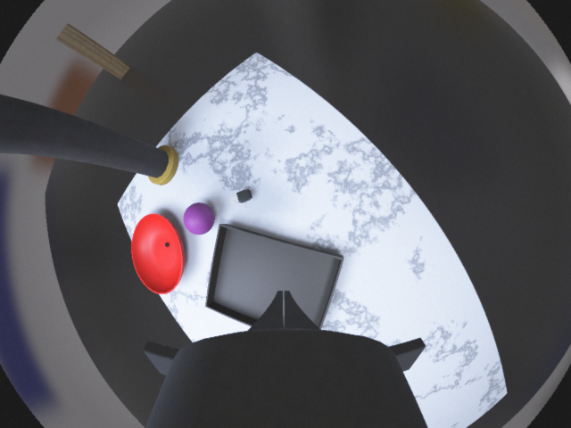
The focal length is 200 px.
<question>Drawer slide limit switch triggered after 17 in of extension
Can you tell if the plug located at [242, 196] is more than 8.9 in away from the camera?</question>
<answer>yes</answer>
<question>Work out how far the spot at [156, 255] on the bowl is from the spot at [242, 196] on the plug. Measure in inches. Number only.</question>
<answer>9.9</answer>
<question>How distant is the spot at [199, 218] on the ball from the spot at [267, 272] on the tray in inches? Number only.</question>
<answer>5.6</answer>
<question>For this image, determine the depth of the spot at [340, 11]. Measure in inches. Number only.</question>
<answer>41.6</answer>
